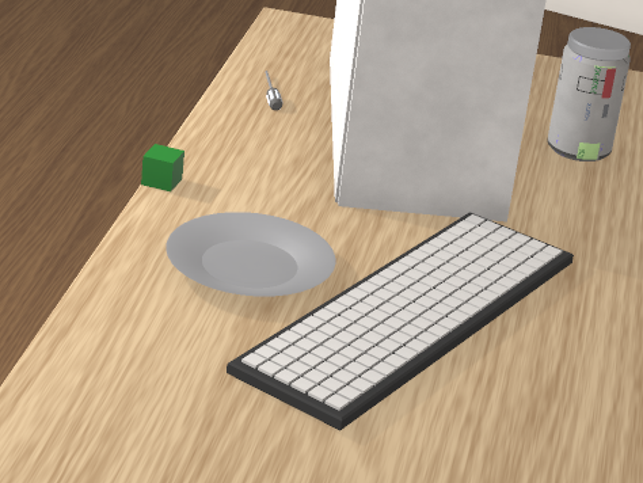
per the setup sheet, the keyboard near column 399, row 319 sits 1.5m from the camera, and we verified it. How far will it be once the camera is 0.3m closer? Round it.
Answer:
1.2m
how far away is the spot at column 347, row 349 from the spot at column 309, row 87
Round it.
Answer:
around 0.6m
